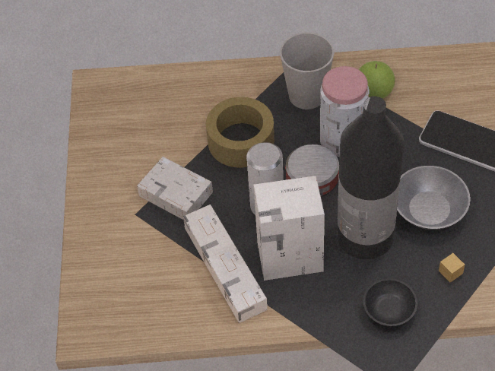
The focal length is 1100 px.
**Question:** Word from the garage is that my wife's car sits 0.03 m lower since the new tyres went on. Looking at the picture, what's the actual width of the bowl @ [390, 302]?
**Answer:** 0.08 m

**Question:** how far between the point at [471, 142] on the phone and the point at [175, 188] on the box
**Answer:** 0.49 m

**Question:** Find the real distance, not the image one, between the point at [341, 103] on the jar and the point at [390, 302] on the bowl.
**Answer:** 0.31 m

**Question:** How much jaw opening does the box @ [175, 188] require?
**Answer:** 0.1 m

